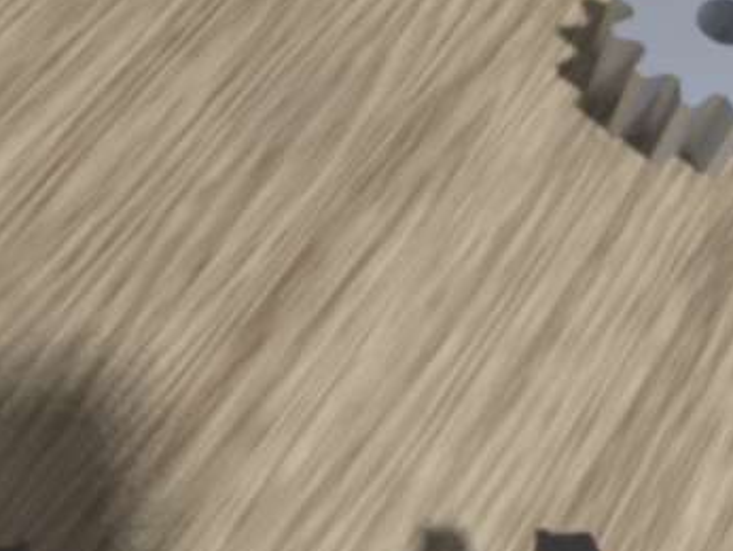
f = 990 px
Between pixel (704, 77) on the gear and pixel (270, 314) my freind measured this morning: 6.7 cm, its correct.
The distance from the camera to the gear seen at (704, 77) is 13.6 cm.
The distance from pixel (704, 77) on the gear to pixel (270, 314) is 6.7 cm.
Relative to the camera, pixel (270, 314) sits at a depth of 13.6 cm.
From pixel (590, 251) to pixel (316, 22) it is 5.6 cm.
